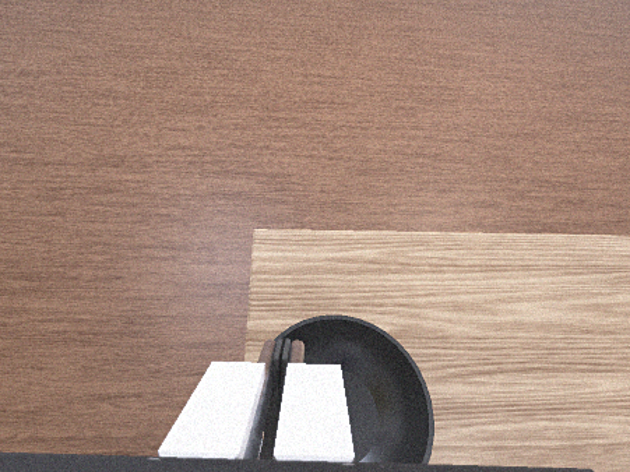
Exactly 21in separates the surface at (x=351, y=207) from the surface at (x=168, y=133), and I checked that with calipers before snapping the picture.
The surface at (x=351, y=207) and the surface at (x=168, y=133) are 21in apart.
